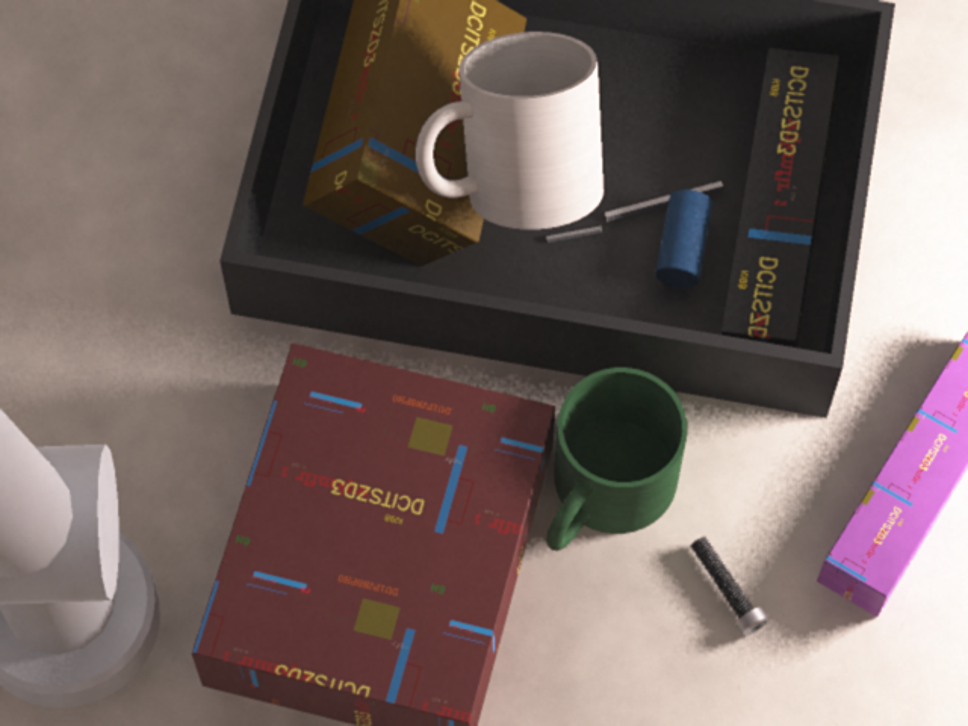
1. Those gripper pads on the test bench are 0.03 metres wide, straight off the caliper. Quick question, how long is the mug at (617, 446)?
about 0.1 metres
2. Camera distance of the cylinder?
about 1.56 metres
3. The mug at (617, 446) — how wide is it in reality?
about 0.07 metres
